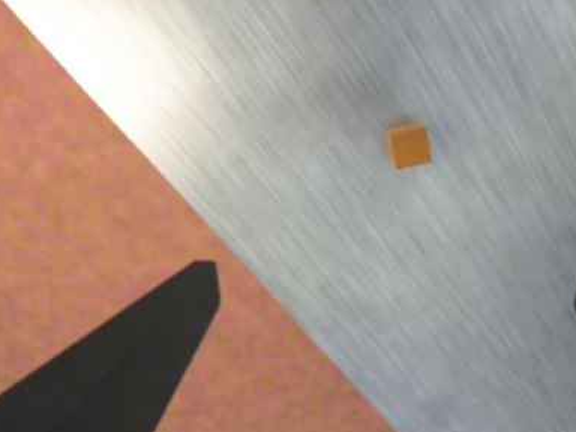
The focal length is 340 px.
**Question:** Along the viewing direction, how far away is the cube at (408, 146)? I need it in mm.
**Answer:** 253

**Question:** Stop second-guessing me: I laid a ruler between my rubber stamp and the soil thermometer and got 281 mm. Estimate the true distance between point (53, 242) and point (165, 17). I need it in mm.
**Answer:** 1292

